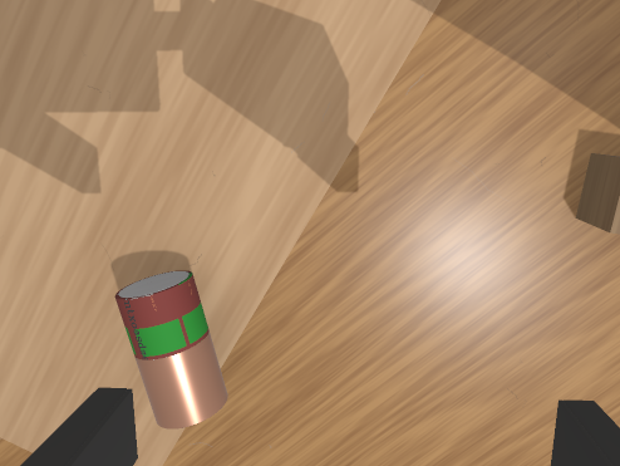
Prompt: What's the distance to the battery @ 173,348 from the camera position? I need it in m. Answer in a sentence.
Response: The depth of the battery @ 173,348 is 0.215m.

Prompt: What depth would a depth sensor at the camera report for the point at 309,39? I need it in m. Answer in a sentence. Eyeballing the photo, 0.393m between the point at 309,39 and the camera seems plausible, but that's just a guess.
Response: The distance between the lens and the point at 309,39 is 0.216m.

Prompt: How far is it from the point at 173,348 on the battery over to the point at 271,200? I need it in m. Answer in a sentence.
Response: The distance from the point at 173,348 on the battery to the point at 271,200 is 0.075m.

